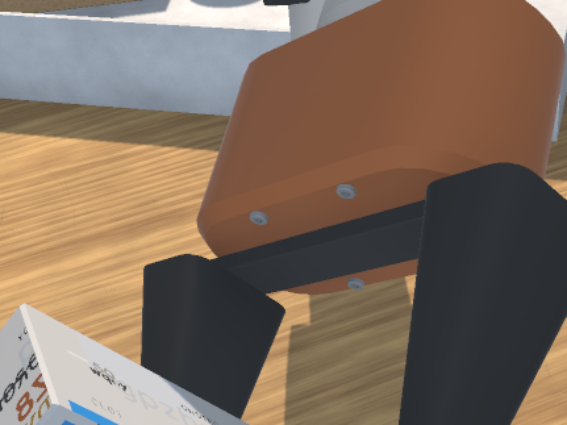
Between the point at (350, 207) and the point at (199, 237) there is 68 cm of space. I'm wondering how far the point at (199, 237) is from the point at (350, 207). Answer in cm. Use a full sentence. A straight line from the point at (350, 207) to the point at (199, 237) would be 68 cm long.
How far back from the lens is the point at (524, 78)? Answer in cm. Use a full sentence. The range from the camera to the point at (524, 78) is 41.2 cm.
